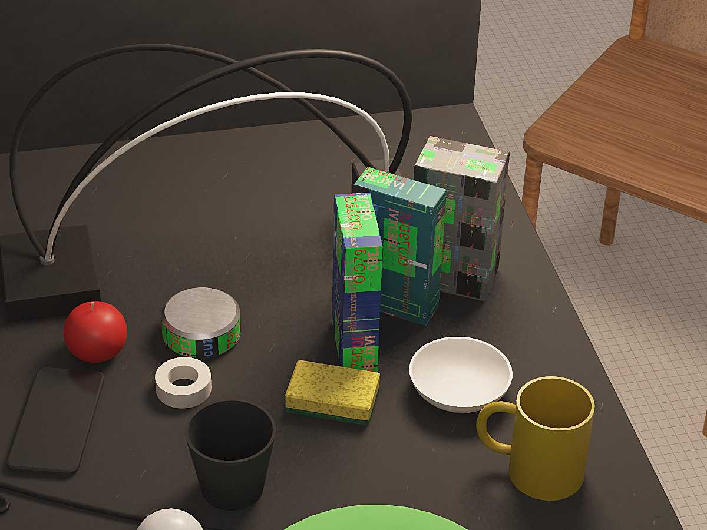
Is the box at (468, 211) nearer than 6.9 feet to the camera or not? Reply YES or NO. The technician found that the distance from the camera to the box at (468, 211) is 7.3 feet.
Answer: NO
